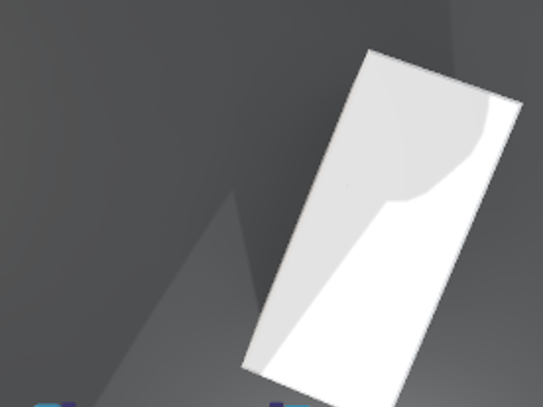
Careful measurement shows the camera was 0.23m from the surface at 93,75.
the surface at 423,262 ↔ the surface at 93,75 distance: 0.111m
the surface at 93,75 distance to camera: 0.23m
